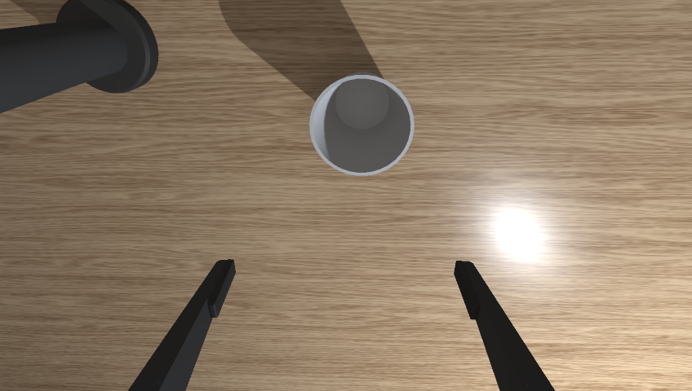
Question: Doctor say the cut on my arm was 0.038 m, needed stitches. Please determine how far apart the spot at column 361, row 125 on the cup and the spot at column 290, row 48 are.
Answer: I'd say 0.105 m.

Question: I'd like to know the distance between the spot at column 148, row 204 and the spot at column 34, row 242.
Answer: Approximately 0.18 m.

